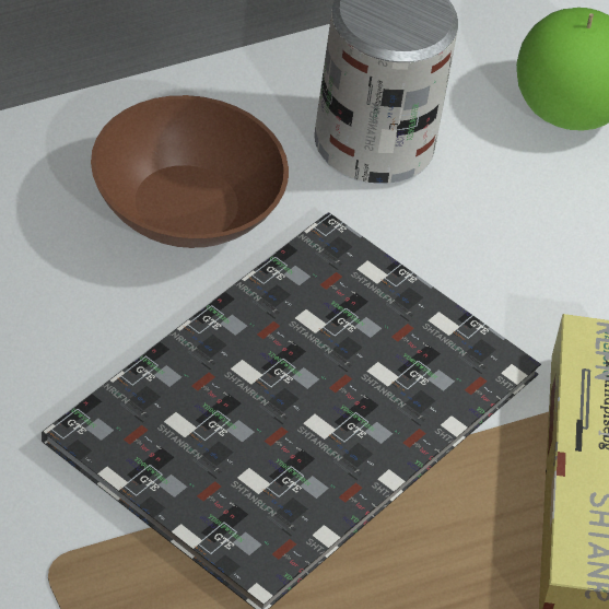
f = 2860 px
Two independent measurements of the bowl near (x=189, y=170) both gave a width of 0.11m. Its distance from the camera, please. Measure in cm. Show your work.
Real span = 11.0 cm (as stated)
Edges: (92, 171), (288, 171)
Span in pixels = 288 − 92 = 196 px
Distance from the camera = focal length × real span / span in pixels = 2860 × 11.0 / 196 = 160.5 cm
